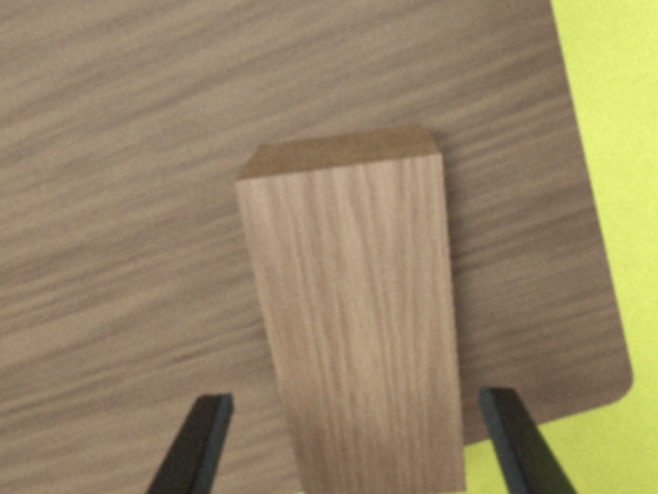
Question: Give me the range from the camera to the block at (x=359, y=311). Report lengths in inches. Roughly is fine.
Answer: It's roughly 6 inches from the lens.

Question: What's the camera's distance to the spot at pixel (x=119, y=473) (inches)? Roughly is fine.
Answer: 9 inches, roughly.

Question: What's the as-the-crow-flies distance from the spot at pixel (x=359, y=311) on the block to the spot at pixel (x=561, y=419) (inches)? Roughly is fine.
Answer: Somewhere around 4 inches.

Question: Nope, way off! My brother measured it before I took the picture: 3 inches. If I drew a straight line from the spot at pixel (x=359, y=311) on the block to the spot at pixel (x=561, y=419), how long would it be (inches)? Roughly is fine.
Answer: 3 inches

